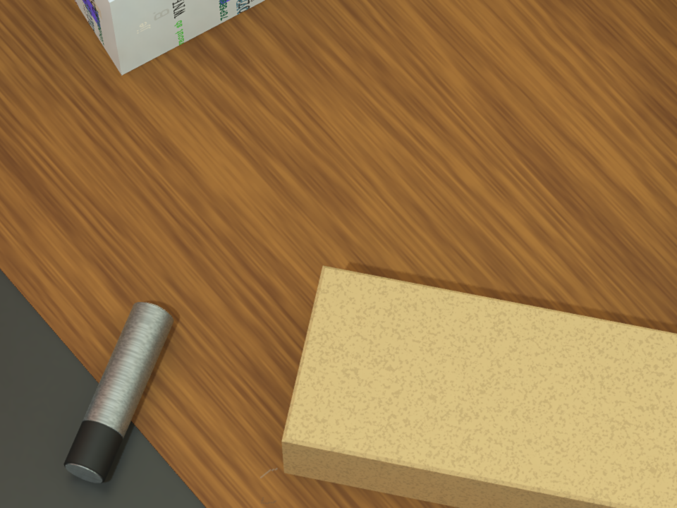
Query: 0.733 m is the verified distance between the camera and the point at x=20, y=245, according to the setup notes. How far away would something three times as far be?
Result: That would be 2.199 m.
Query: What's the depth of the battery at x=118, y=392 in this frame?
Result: Depth: 0.707 m.
